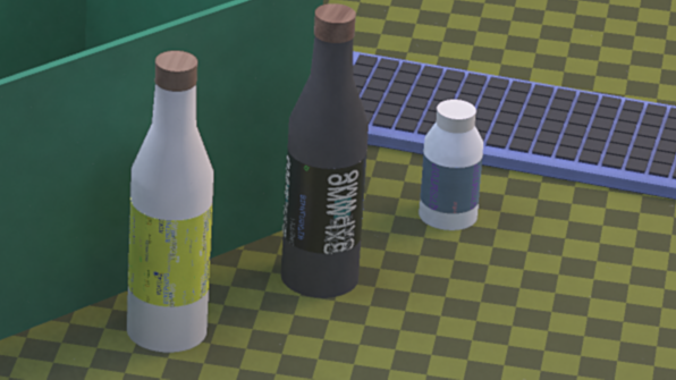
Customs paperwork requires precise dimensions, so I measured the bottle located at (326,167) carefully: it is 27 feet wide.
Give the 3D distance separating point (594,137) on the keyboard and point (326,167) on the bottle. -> 1.1 feet
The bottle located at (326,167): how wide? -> I think there's been a mix-up: it looks like 0.2 feet, not 27 feet.
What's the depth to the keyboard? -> Around 9 feet.
